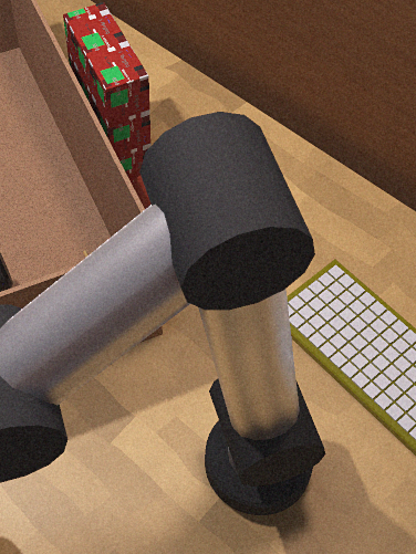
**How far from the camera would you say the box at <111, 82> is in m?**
1.17 m

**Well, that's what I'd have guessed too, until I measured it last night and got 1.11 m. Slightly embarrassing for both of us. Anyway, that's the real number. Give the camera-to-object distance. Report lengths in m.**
1.11 m

